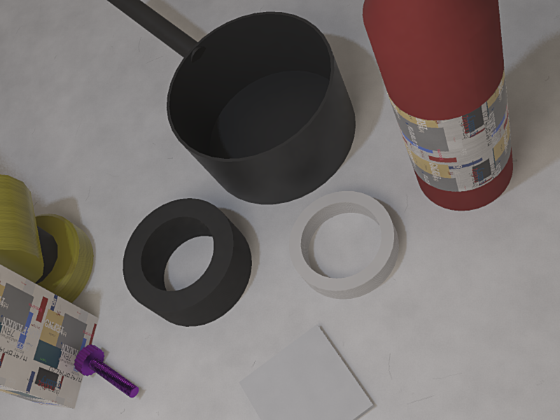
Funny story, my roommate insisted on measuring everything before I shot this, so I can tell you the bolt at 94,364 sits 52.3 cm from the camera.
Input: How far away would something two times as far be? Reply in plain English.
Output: Going by the figure you gave, it's 104.6 cm.
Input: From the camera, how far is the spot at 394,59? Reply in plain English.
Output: The camera sees the spot at 394,59 at a depth of 35.7 cm.
